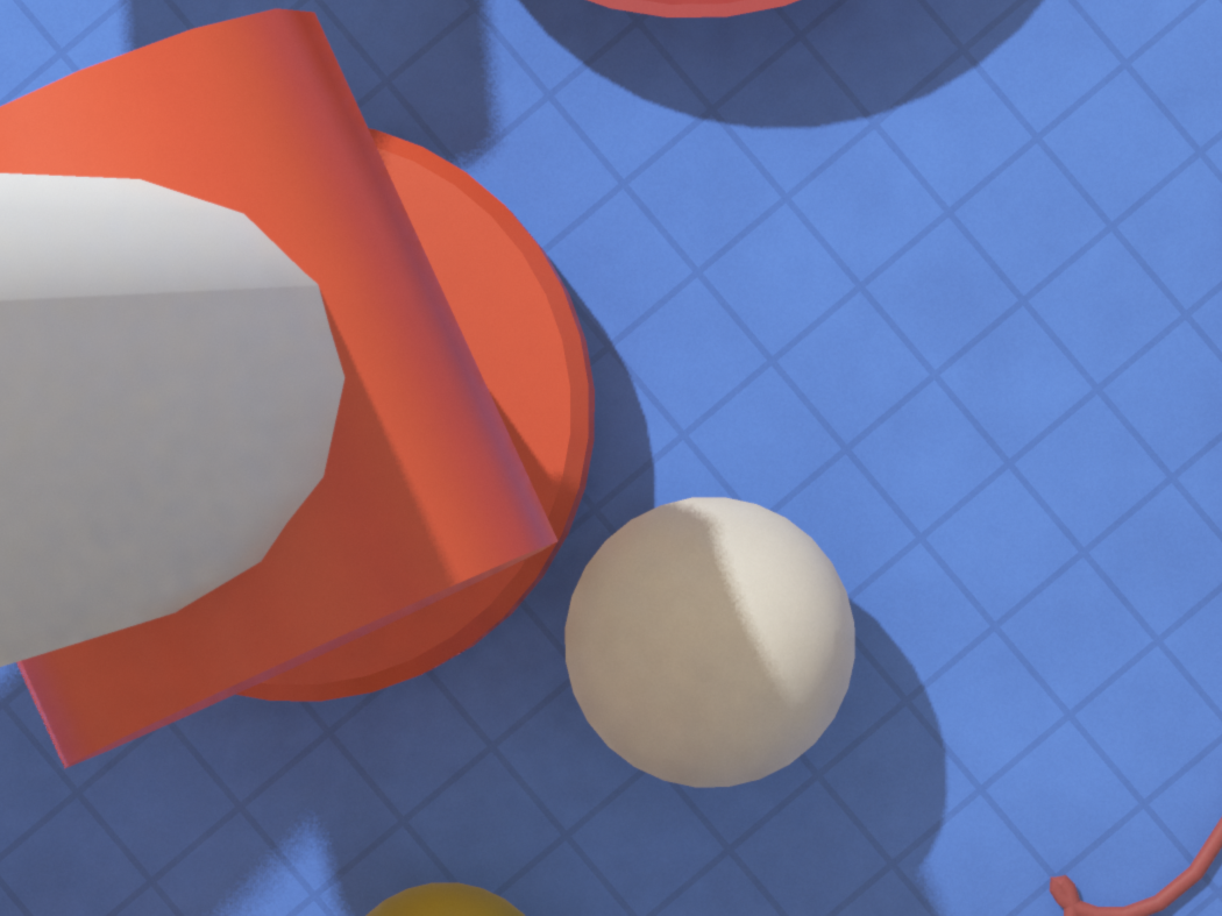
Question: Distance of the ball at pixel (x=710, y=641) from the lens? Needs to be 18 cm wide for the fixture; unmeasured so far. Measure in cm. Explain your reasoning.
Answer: Real size ≈ 6.5 cm
Opposite edges: (566, 641), (853, 641)
Size in the image = 853 - 566 = 287 px
Focal length ≈ 4070 px
Depth = focal length · real size / size in the image = 4070 · 6.5 / 287 = 92.2 cm
